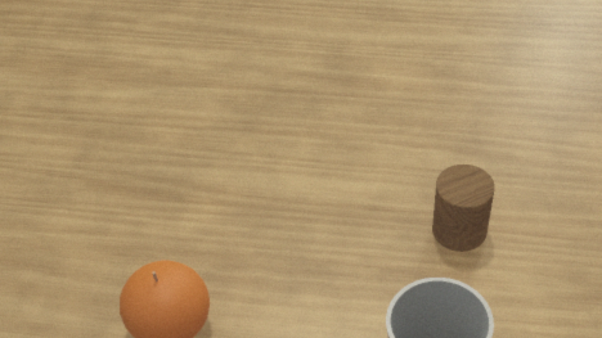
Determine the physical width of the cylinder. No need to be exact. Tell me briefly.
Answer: The physical width of the cylinder comes out to 5 cm.
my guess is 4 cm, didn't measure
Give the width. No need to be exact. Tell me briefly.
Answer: The width across the cylinder works out to 5 cm.
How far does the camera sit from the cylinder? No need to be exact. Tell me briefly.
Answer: The range from the camera to the cylinder is 67 cm.
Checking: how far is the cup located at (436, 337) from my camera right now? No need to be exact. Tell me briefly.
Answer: Measured from the camera, the cup located at (436, 337) is 60 cm away.
